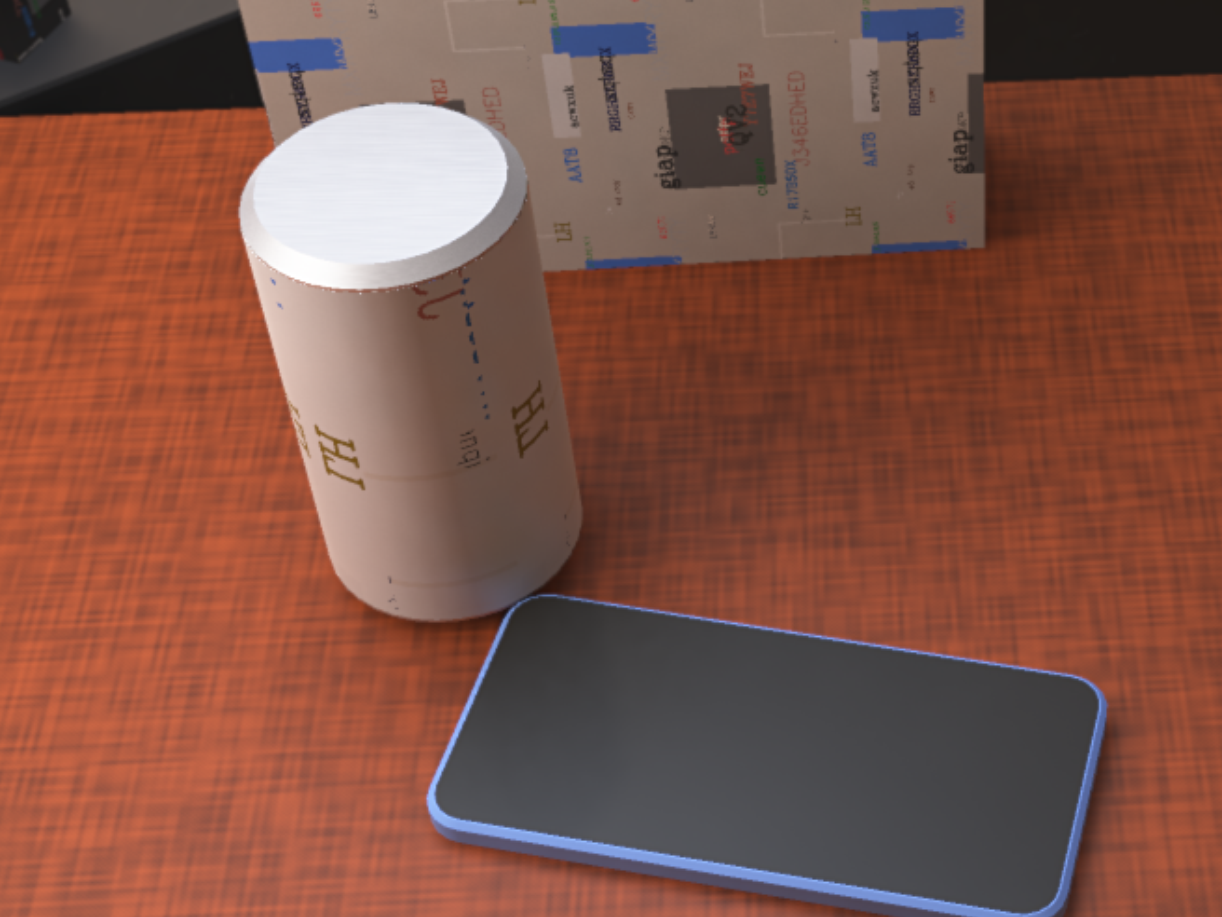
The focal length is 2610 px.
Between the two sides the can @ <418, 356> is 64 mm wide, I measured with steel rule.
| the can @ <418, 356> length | 133 mm |
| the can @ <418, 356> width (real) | 64 mm |
